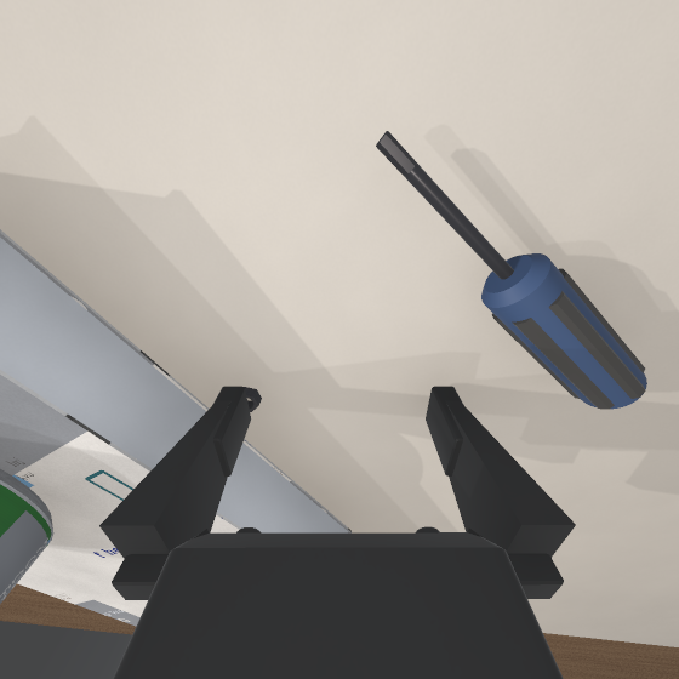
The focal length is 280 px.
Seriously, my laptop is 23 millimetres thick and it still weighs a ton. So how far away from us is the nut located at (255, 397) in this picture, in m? about 0.121 m
